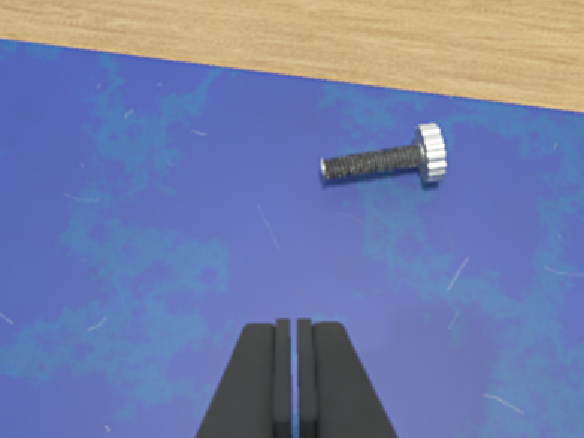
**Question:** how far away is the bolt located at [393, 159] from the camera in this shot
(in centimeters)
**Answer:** 28.2 cm.

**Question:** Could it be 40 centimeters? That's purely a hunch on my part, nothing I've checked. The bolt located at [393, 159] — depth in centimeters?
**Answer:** 28.2 cm.

